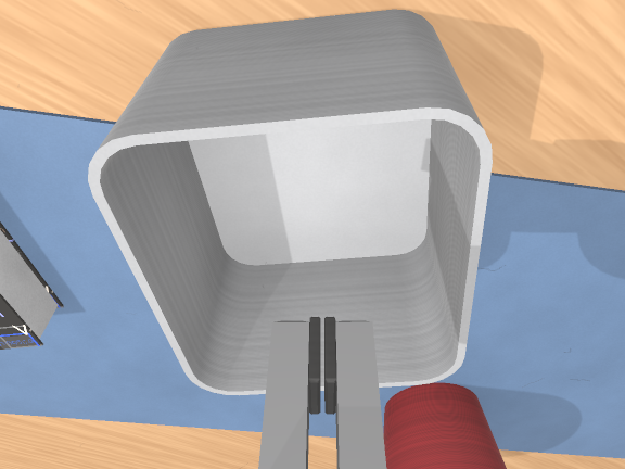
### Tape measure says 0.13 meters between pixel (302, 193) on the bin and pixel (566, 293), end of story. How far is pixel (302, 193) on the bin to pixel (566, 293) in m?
0.13 meters

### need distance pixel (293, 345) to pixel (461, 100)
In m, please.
0.059 meters

